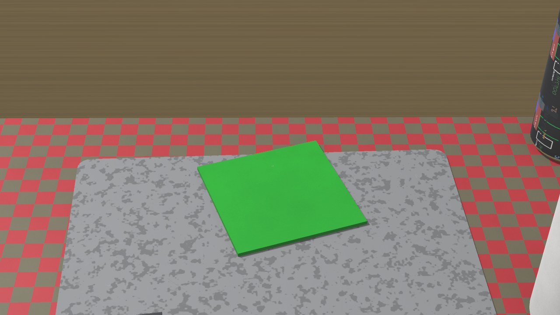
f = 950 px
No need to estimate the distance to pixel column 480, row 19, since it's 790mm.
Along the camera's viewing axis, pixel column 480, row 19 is 790mm out.
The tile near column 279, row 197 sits 464mm from the camera.
